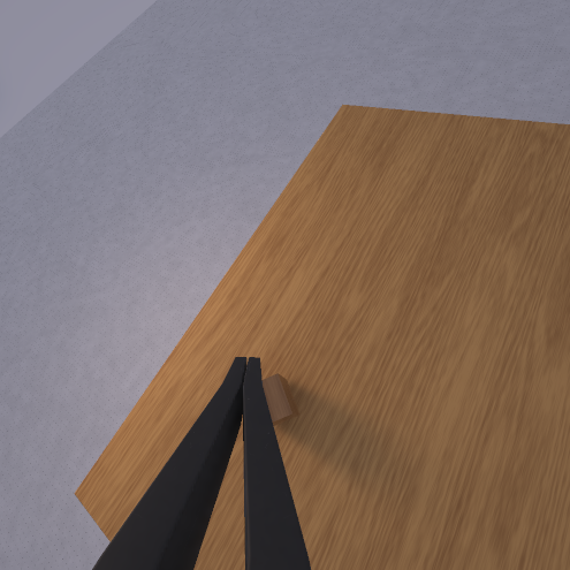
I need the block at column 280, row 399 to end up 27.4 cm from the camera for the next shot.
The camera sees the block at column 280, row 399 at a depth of 31.9 cm.
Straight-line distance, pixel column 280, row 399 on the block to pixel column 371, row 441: 12.8 cm.
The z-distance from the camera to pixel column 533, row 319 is 35.9 cm.
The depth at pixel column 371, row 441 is 32.9 cm.
